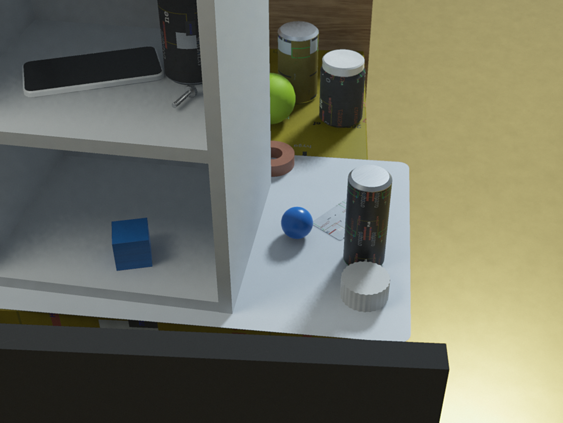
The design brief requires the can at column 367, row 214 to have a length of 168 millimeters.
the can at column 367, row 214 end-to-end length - 122 millimeters
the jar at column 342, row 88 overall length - 121 millimeters
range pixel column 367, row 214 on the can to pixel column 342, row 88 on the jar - 338 millimeters
